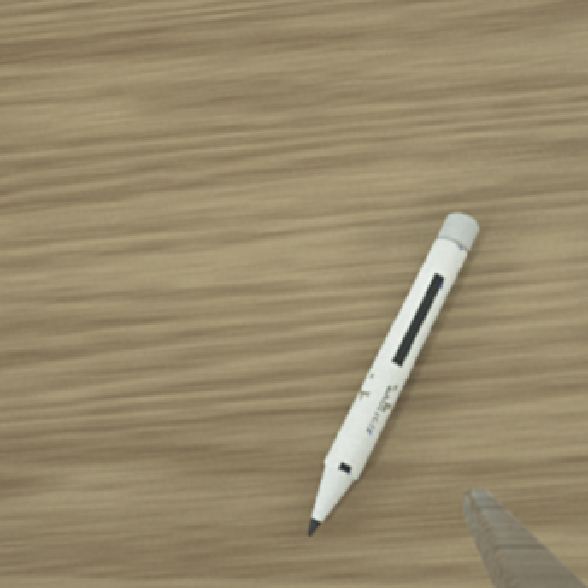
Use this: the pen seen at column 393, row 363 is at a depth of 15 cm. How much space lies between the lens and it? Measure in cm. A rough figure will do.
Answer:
15 cm
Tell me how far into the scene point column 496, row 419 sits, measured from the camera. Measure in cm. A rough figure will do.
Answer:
15 cm
